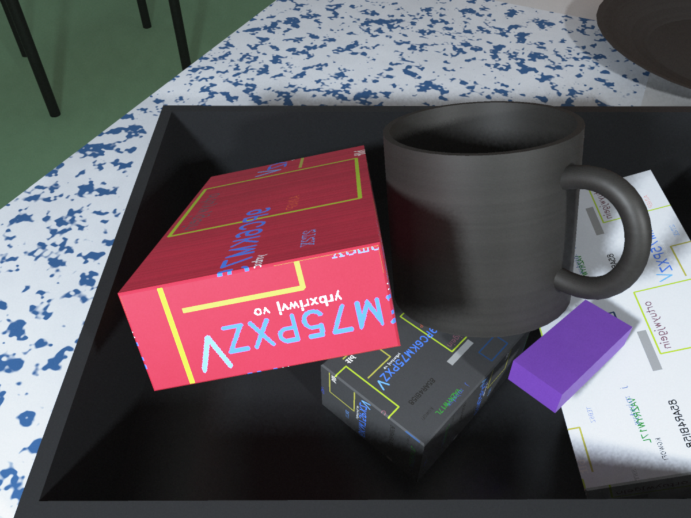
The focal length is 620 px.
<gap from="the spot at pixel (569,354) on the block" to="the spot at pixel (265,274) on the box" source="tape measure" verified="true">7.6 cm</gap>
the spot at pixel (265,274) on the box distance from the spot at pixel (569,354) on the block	7.6 cm
